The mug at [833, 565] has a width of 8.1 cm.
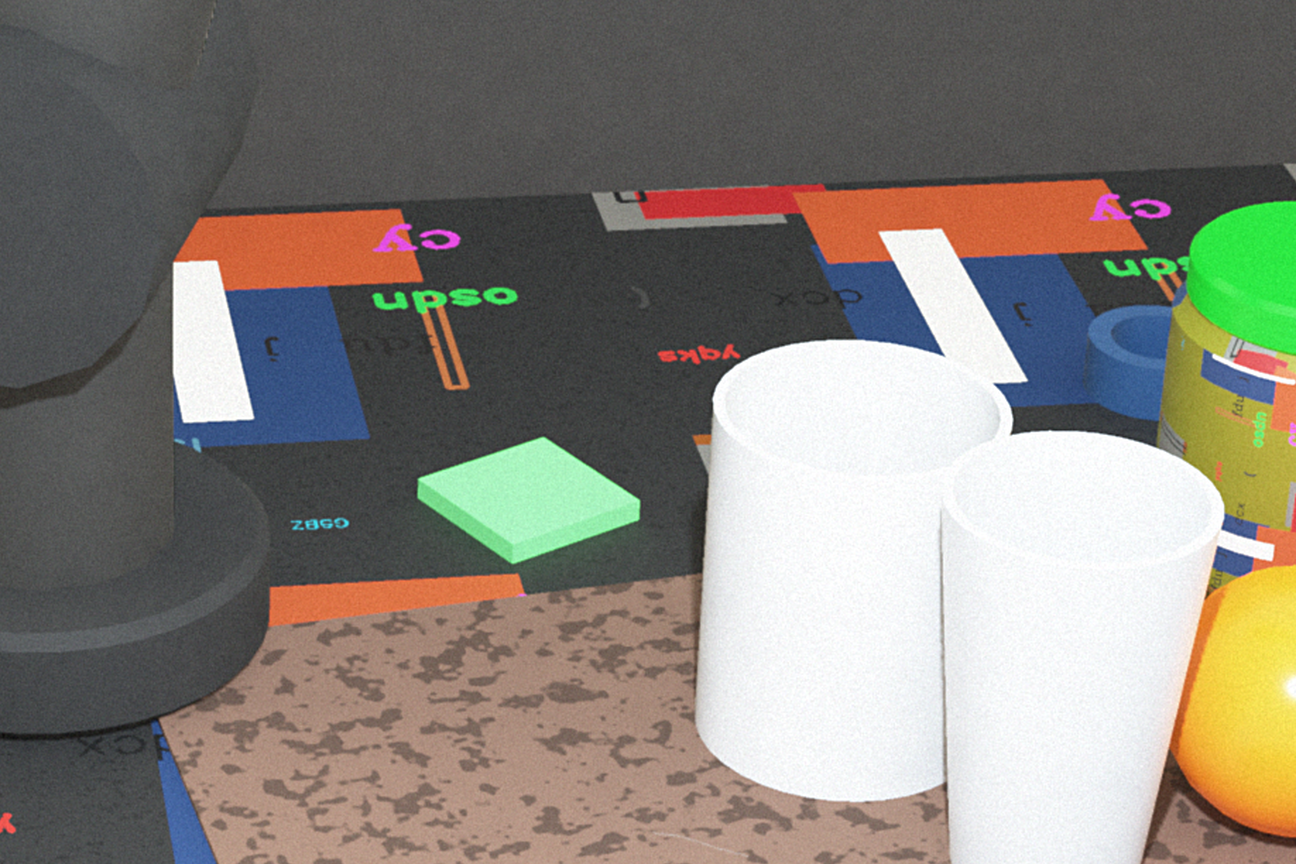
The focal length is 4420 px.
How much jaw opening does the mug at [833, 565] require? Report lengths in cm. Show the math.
Physical size = 8.1 cm (your figure)
No estimate is needed, so the answer is 8.1 cm.
